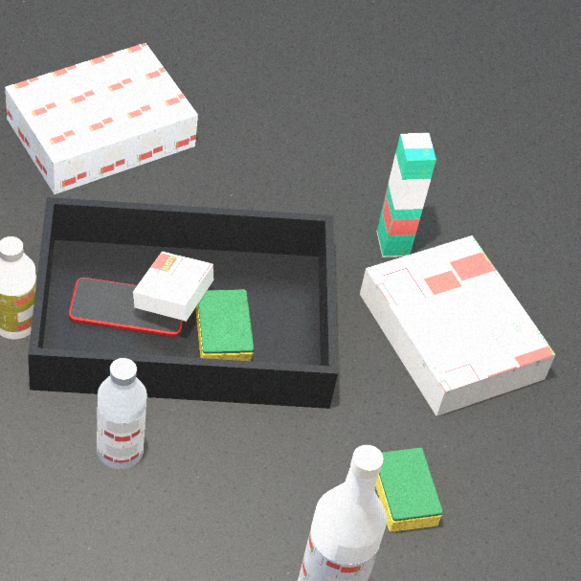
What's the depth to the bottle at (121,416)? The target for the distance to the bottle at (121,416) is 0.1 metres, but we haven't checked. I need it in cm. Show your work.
Actual size ~ 5.5 cm
Edges: (98, 412), (145, 414)
Size in the image = sqrt((145 - 98)**2 + (414 - 412)**2) = 47 px
Focal length ~ 1510 px
Distance from the camera = focal length * actual size / size in the image = 1510 * 5.5 / 47 = 176.7 cm
